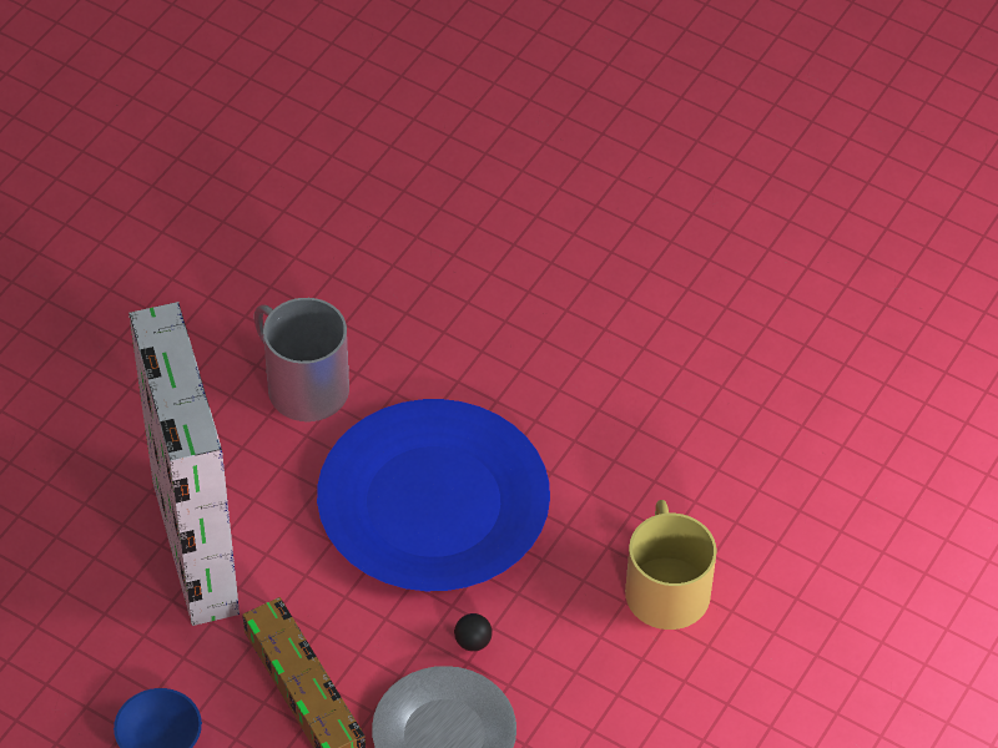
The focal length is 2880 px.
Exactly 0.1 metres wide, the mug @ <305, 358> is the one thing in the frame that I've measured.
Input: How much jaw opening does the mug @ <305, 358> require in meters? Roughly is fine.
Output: 0.1 metres.
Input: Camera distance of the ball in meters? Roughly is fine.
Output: About 3.3 metres.
